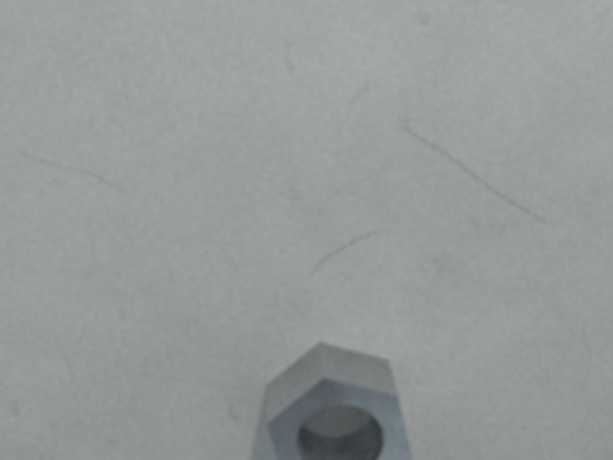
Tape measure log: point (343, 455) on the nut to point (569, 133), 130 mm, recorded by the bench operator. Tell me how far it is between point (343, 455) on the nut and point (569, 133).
130 mm
